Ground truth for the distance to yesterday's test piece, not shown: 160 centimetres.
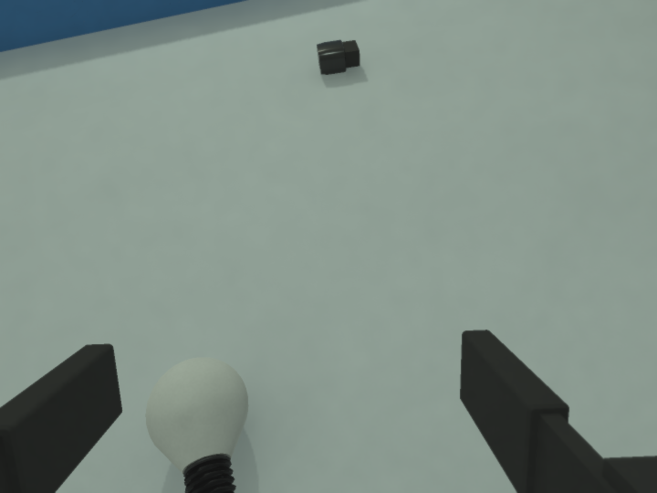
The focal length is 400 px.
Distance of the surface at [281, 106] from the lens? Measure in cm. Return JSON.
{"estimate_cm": 29.6}
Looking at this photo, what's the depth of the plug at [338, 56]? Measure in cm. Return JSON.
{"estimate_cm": 30.9}
